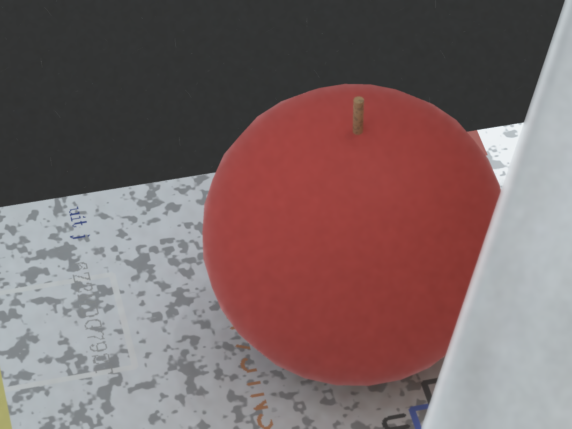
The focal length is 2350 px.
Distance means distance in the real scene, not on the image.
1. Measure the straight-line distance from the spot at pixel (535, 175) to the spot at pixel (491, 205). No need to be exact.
0.29 m
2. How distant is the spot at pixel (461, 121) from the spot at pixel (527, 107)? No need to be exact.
0.03 m
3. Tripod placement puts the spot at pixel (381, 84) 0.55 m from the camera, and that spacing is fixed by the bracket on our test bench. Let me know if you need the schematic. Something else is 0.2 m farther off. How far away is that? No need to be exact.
0.75 m
